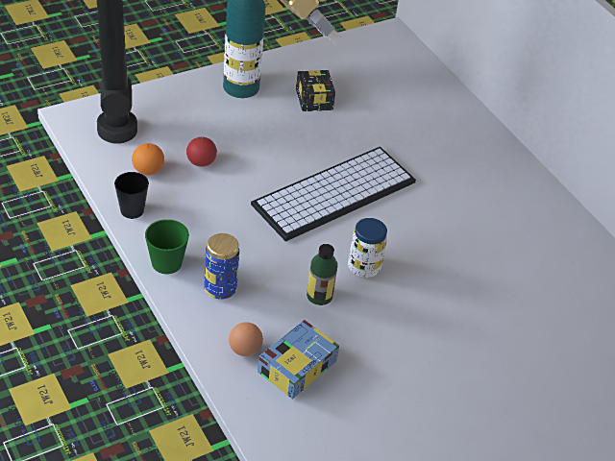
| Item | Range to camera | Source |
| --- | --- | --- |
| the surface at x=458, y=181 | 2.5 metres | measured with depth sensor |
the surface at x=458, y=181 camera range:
2.5 metres
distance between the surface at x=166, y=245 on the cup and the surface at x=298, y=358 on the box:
0.4 metres
